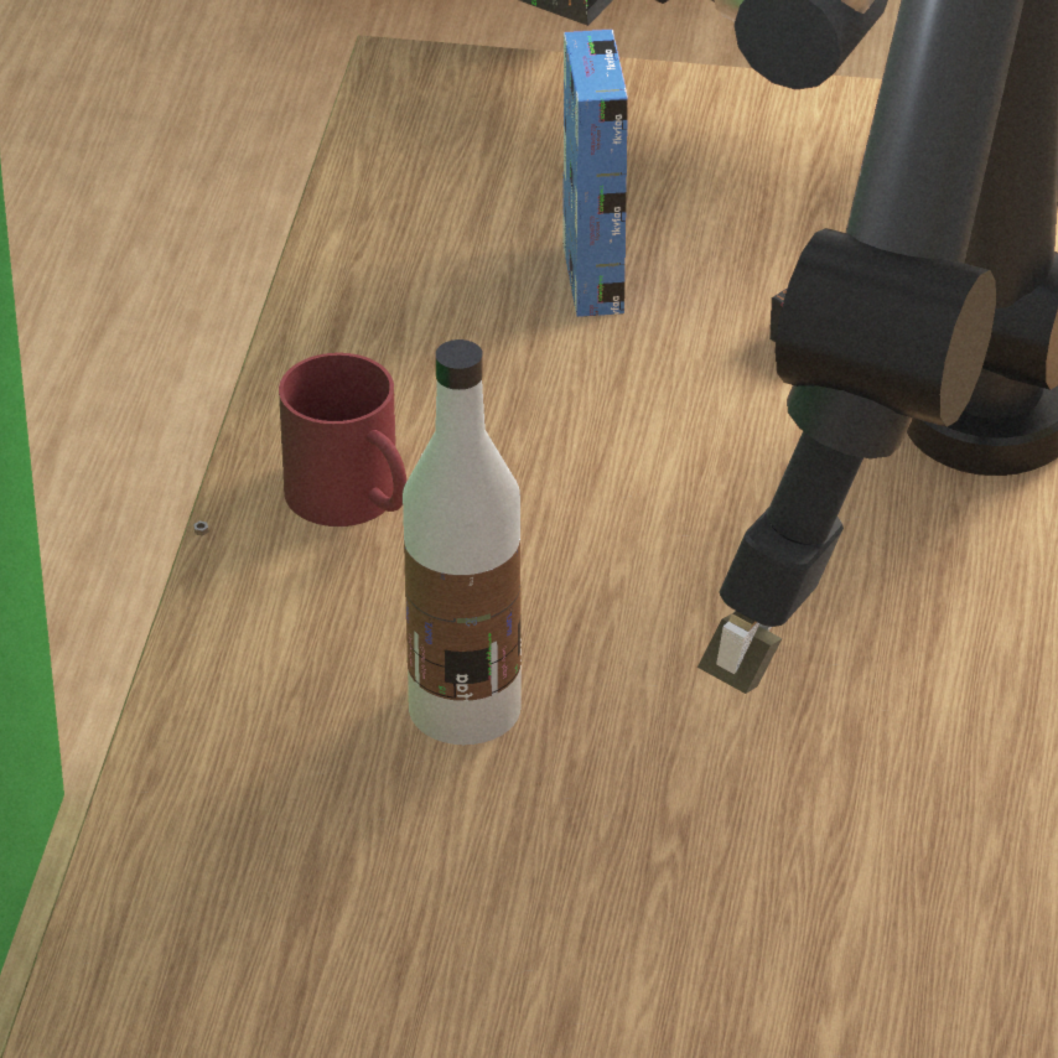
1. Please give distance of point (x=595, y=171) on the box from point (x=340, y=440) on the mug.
Just about 31 cm.
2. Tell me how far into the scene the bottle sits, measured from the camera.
273 cm.
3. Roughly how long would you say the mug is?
My estimate is 12 cm.
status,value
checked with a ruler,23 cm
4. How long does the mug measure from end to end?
23 cm.
